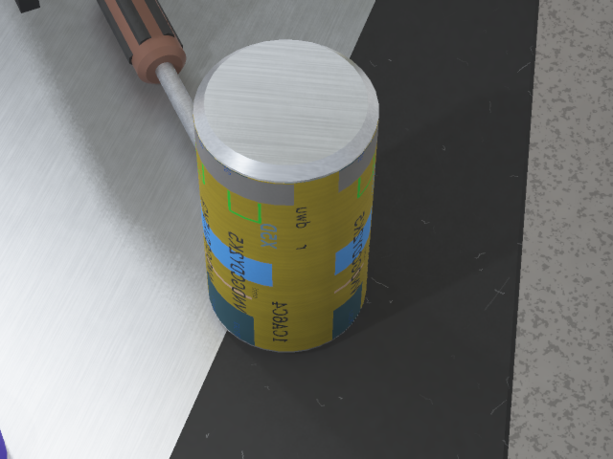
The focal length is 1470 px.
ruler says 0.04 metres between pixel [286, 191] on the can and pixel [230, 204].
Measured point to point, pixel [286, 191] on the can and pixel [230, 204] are 0.04 metres apart.
